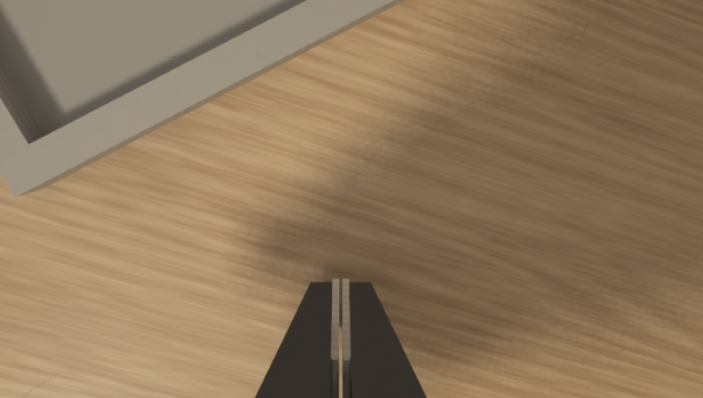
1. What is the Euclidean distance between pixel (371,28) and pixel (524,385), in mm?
94
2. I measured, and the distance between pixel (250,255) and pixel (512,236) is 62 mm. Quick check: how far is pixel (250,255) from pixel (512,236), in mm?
62
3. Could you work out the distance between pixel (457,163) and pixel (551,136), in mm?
23
